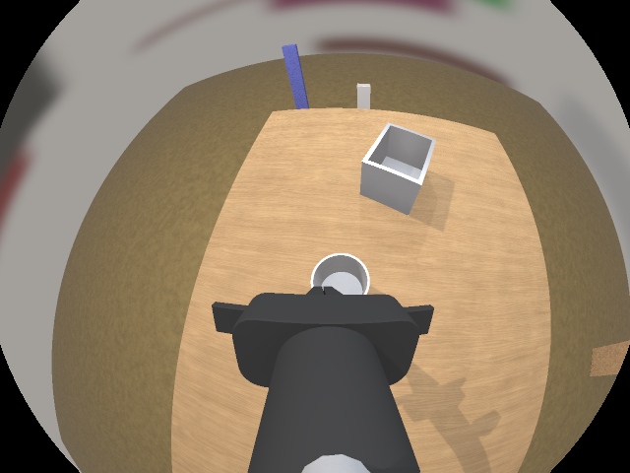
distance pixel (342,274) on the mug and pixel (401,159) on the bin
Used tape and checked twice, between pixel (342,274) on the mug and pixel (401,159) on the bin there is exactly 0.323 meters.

0.323 meters

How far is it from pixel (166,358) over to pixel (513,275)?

1.944 meters

